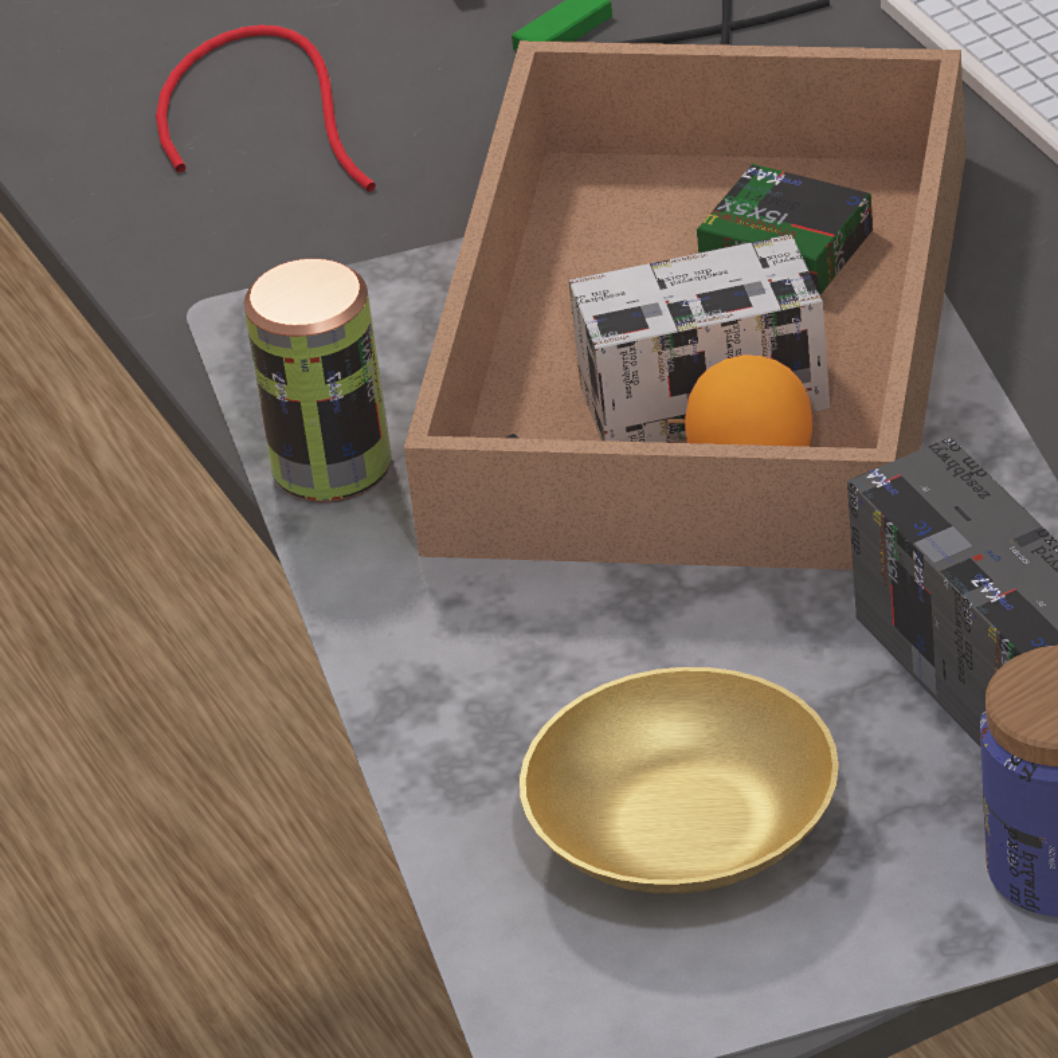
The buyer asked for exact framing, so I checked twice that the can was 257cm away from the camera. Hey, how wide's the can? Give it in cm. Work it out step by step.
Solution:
Depth = 257.0 cm (as stated)
Edge pixels: (257, 391), (379, 370)
Size in pixels = sqrt((379 - 257)^2 + (391 - 370)^2) = 124 px
Focal length ≈ 4800 px
Actual size = depth * size in pixels / focal length = 257.0 * 124 / 4800 = 6.6 cm
